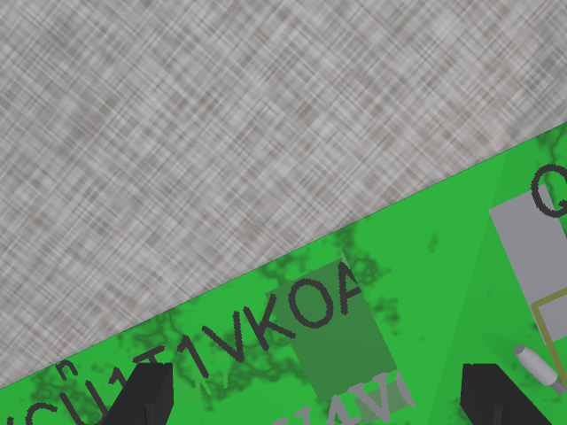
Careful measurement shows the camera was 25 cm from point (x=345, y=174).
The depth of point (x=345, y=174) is 25 cm.
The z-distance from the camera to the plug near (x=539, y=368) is 26 cm.
